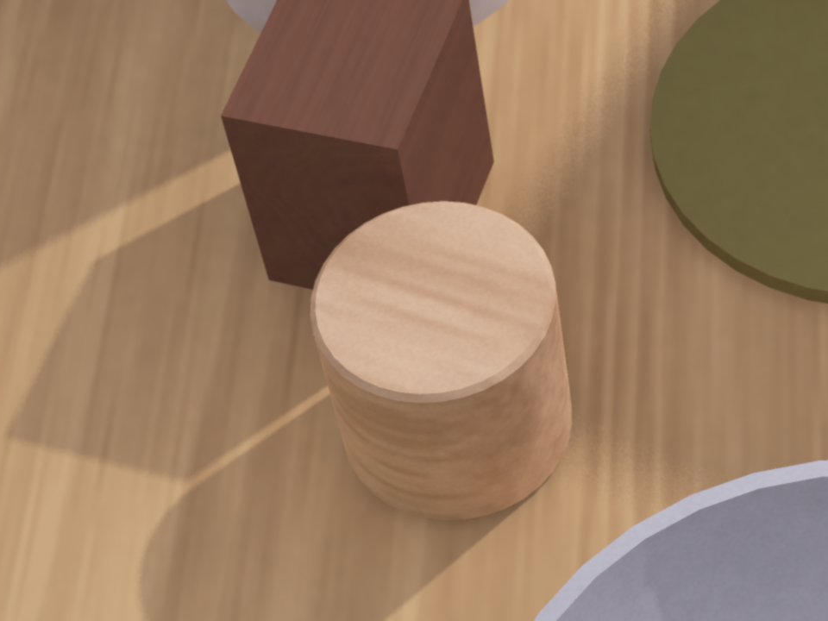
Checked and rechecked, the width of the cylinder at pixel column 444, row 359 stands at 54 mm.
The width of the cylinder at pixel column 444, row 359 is 54 mm.
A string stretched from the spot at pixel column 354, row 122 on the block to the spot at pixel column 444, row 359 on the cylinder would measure 64 mm.
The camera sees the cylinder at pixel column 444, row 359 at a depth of 539 mm.
